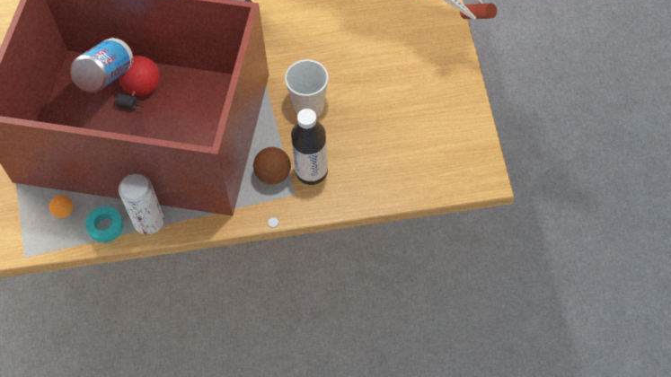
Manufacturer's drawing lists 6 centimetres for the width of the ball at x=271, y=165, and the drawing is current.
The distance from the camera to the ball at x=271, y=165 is 166 centimetres.
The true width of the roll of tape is 5 centimetres.
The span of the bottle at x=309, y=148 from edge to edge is 5 centimetres.
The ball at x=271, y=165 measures 6 centimetres across.
